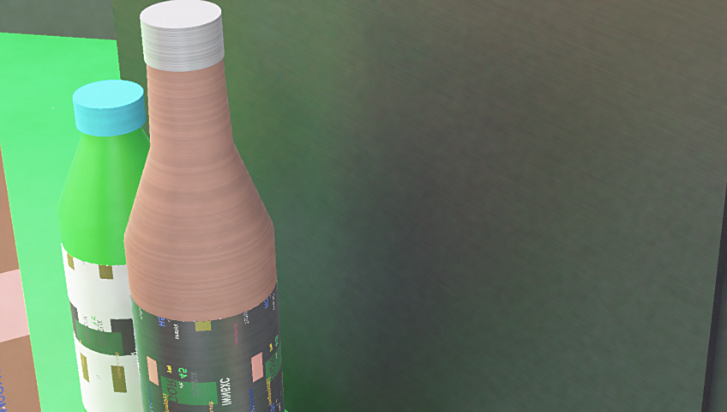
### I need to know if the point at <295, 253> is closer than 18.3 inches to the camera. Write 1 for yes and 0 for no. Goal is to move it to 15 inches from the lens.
0

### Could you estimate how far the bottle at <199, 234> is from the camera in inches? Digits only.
21.6

